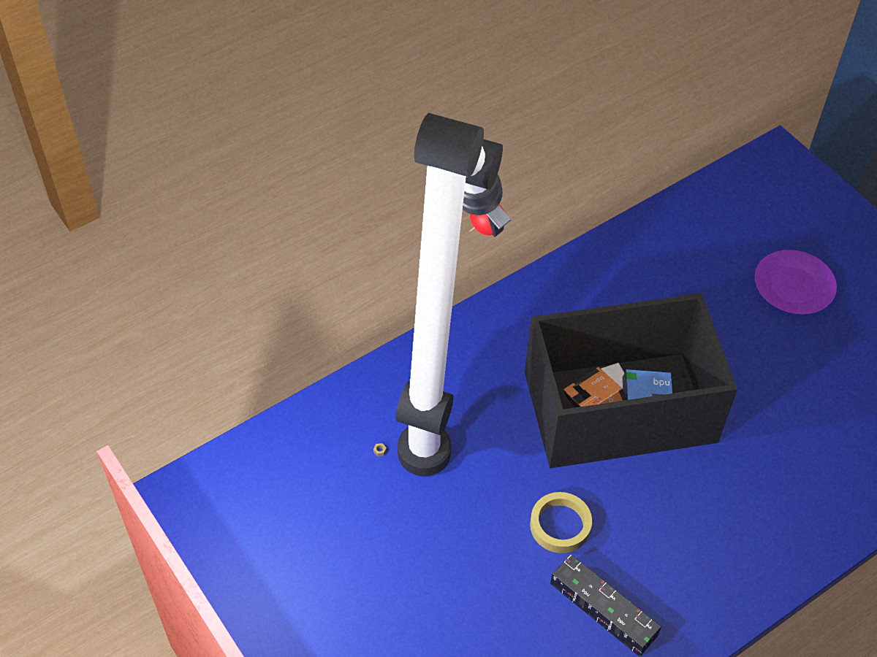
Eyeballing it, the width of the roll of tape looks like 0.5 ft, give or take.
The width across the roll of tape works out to 0.3 ft.
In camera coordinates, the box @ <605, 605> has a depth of 6.9 ft.
